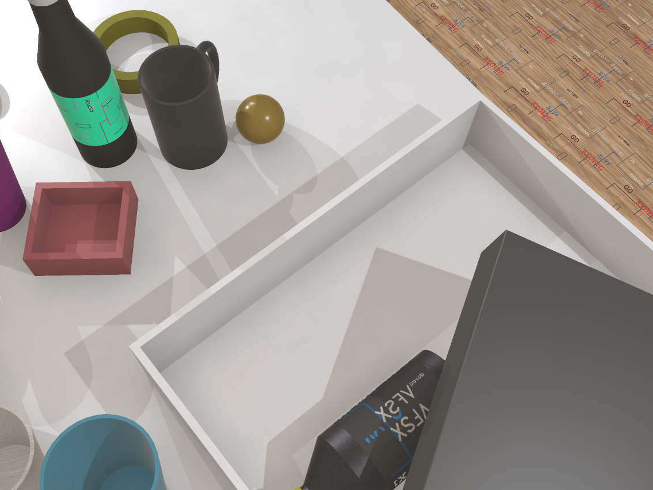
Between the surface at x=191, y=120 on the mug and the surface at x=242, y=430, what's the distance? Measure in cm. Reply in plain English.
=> That's roughly 28.6cm.
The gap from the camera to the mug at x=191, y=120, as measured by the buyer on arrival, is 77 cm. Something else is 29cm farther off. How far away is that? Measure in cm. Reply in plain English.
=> That would be 106cm.
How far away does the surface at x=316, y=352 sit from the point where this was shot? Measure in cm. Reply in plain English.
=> It's 74.6cm away.
